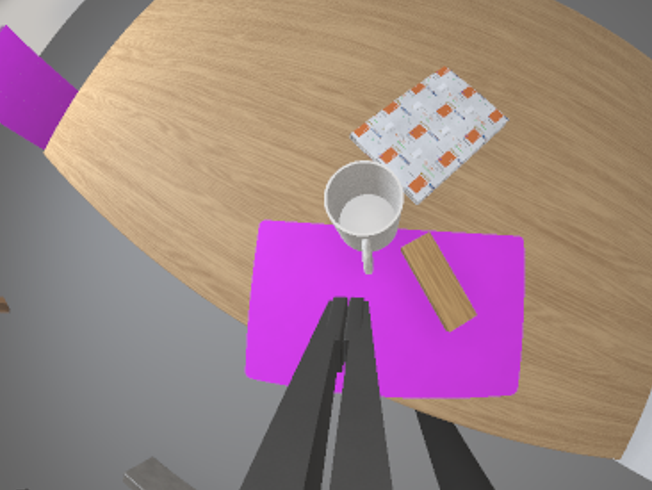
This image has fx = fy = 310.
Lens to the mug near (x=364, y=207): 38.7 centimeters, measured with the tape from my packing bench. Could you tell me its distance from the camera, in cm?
38.7 centimeters

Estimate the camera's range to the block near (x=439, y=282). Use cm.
33.5 centimeters

